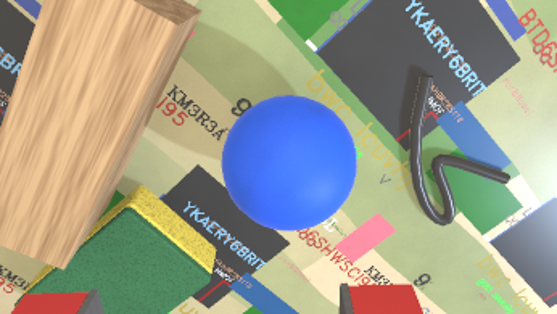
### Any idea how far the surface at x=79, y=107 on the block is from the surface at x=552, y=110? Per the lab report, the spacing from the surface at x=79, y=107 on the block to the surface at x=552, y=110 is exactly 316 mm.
316 mm

